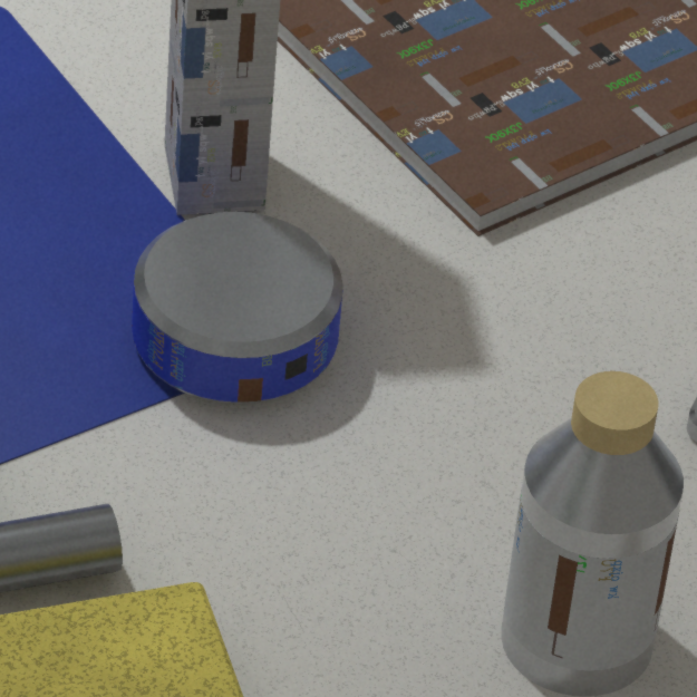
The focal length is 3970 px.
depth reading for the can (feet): 5.2
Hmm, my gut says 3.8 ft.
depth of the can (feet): 5.2
